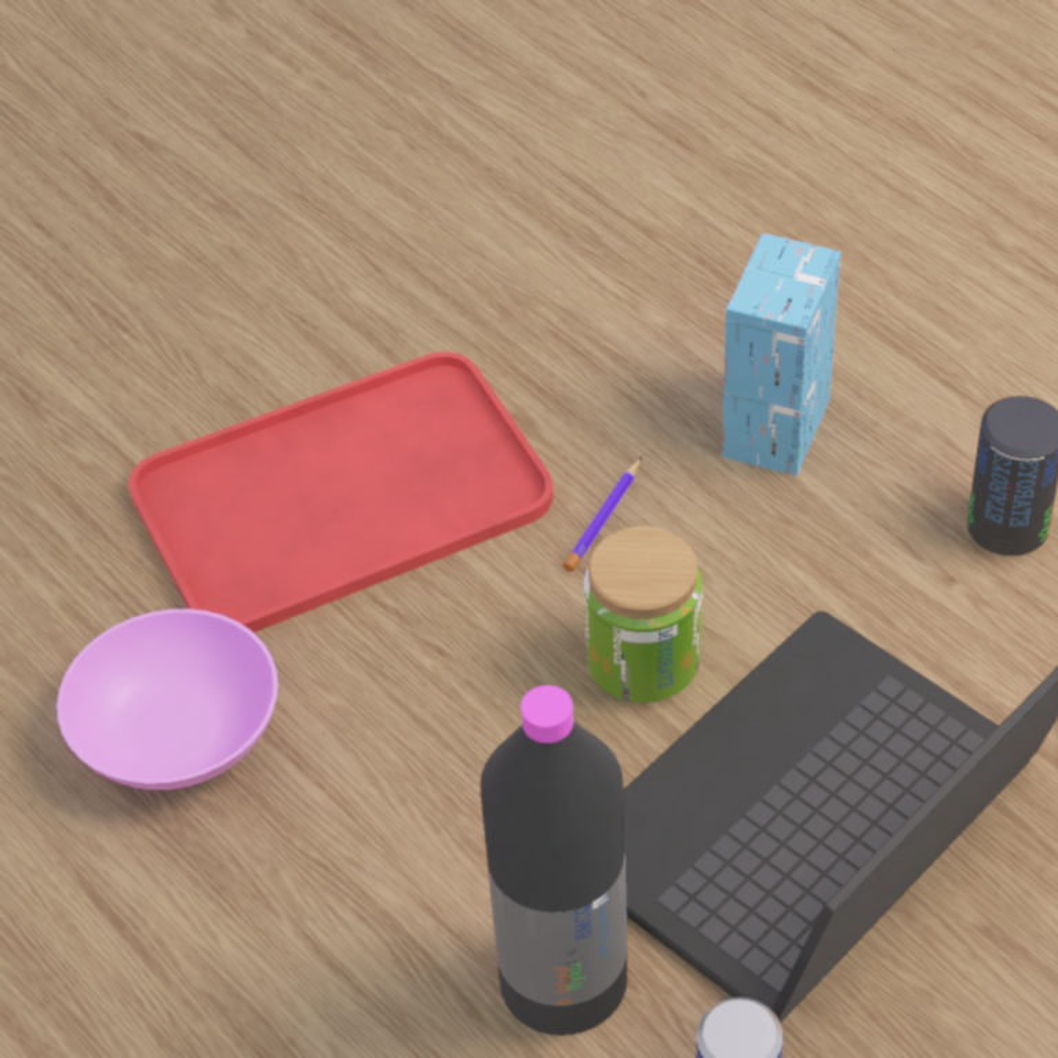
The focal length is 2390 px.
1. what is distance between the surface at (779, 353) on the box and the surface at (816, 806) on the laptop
The distance is about 0.36 meters.
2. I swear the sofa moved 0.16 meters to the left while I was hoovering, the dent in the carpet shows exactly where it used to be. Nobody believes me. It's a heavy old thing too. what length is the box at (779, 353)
It's about 0.19 meters long.
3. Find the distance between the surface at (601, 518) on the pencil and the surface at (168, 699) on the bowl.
About 0.37 meters.
